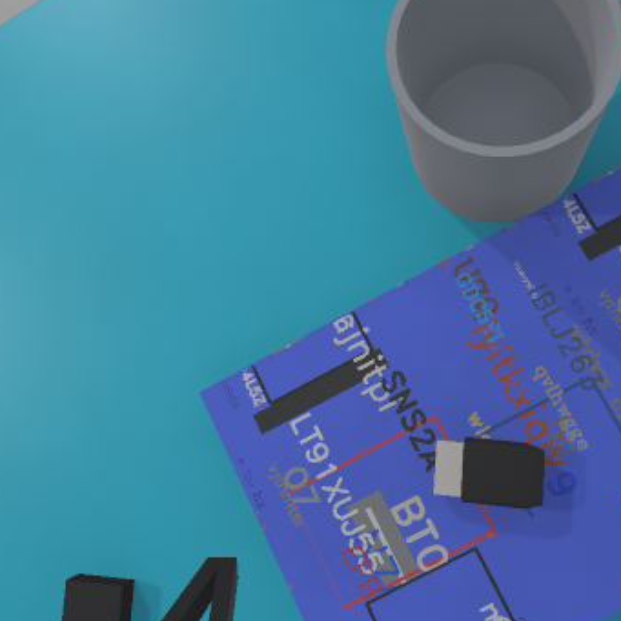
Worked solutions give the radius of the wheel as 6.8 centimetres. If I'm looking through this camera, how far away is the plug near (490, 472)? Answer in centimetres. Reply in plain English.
The range from the camera to the plug near (490, 472) is 29.8 centimetres.
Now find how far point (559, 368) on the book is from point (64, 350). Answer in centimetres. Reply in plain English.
Point (559, 368) on the book and point (64, 350) are 20.6 centimetres apart.
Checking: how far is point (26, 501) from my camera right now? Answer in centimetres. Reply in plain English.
The distance between the lens and point (26, 501) is 35.7 centimetres.
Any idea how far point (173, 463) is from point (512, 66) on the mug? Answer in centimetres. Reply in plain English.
The direct distance between point (512, 66) on the mug and point (173, 463) works out to 21.5 centimetres.
